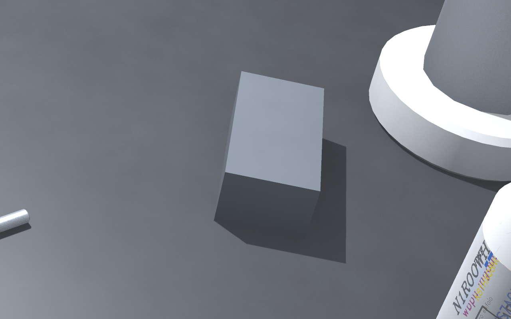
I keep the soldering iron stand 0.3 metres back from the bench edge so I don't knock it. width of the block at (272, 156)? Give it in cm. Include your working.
Depth ~ 52.0 cm
Edge pixels: (226, 145), (321, 164)
Span in the image = sqrt((321 - 226)**2 + (164 - 145)**2) = 97 px
Focal length ~ 940 px
Real span = depth * span in the image / focal length = 52.0 * 97 / 940 = 5.4 cm
